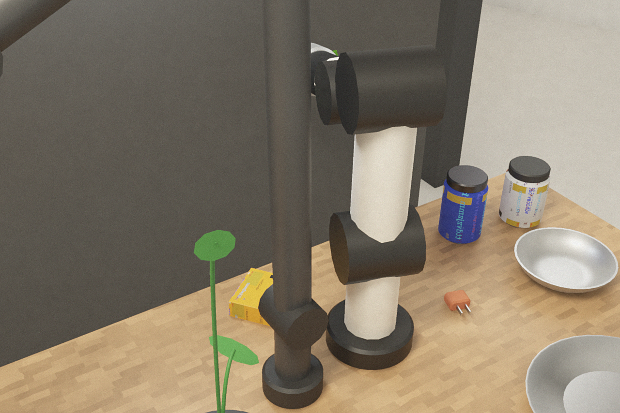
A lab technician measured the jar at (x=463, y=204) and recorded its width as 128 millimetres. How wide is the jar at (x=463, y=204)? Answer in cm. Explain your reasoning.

Physical size = 12.8 cm (your figure)
There's nothing to calculate: the width is 12.8 cm.
